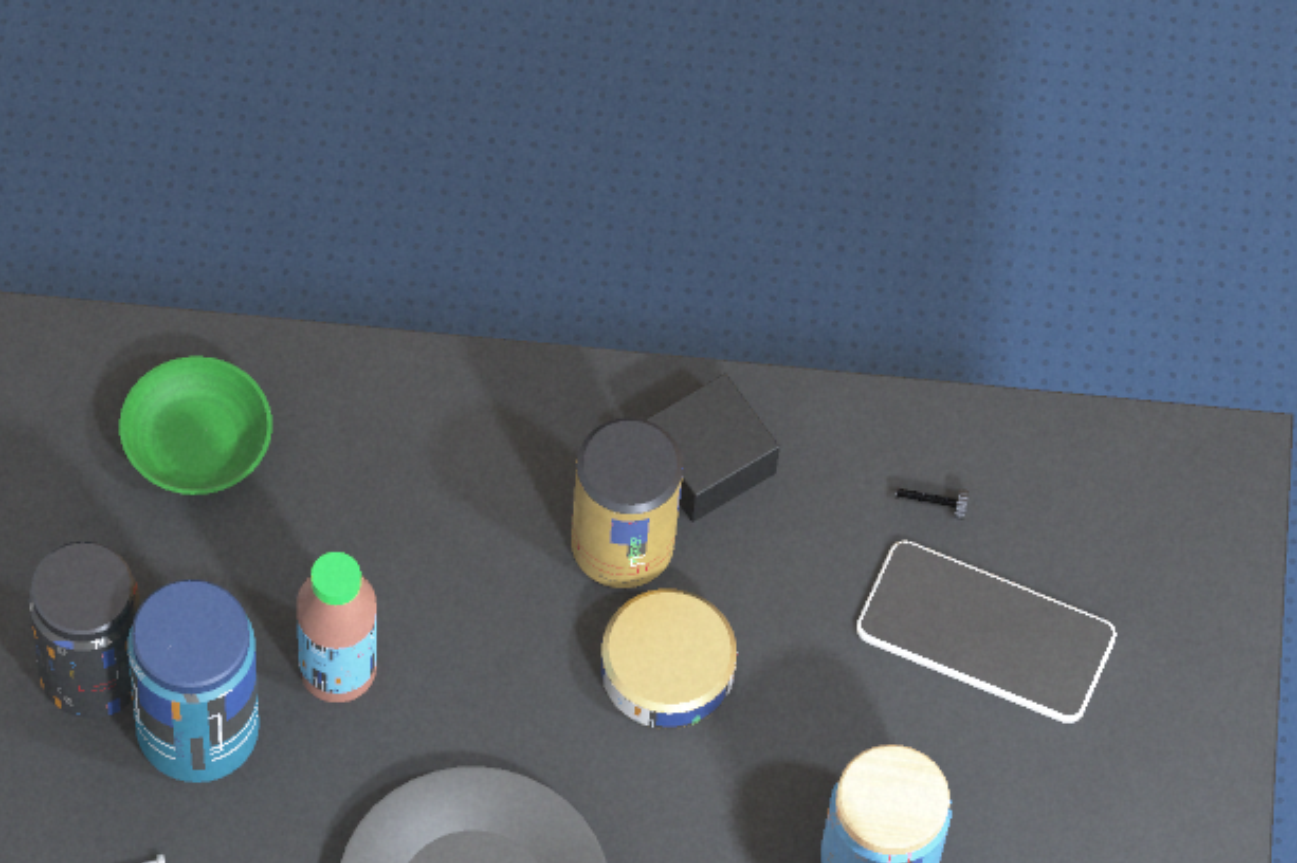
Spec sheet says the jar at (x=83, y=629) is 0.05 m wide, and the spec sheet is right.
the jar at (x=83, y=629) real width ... 0.05 m
